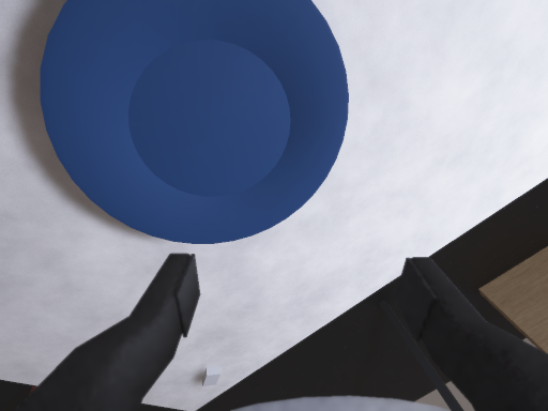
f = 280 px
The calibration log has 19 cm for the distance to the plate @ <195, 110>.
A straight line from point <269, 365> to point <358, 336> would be 61.5 cm long.
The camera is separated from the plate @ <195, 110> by 19 cm.
